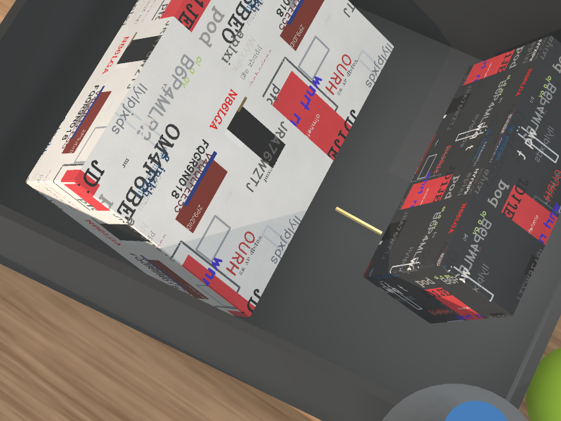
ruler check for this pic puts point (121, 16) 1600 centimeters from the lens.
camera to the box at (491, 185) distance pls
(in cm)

86.8 centimeters

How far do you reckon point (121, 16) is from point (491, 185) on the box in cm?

33 centimeters

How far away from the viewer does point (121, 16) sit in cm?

It looks closer to 104 centimeters, so I'd double-check that 1600 centimeters.

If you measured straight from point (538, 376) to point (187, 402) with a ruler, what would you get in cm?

23.2 centimeters

